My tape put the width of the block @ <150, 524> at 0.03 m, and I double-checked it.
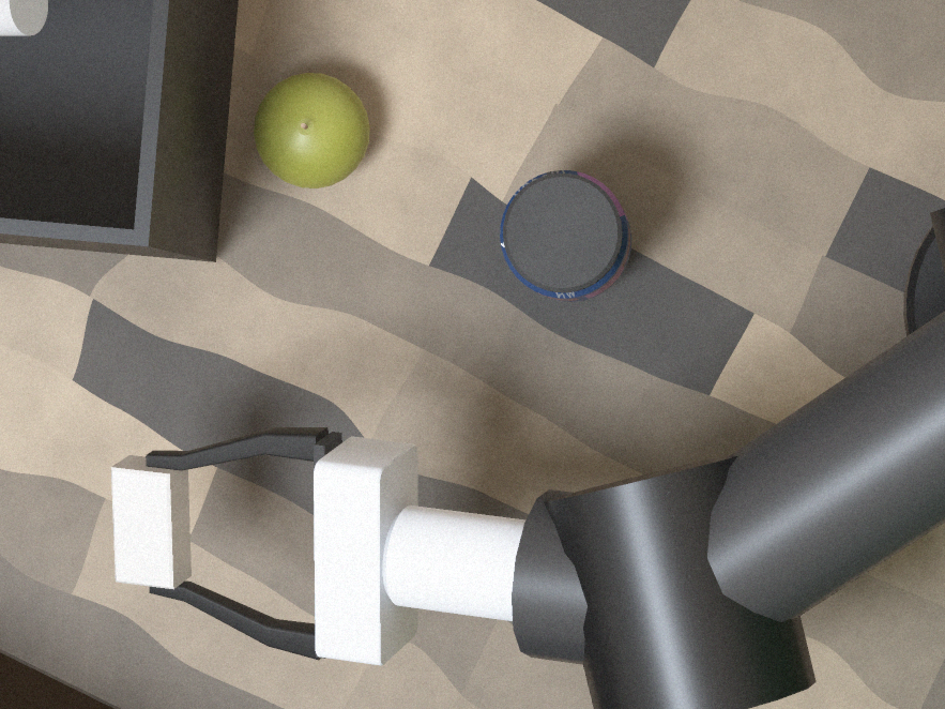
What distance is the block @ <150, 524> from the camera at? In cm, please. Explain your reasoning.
Real span ≈ 3.0 cm, as given
Edges: (114, 523), (188, 520)
Apparent span = sqrt((188 - 114)^2 + (523 - 520)^2) = 74 px
Focal length ≈ 3420 px
Distance = focal length * real span / apparent span = 3420 * 3.0 / 74 = 138.6 cm
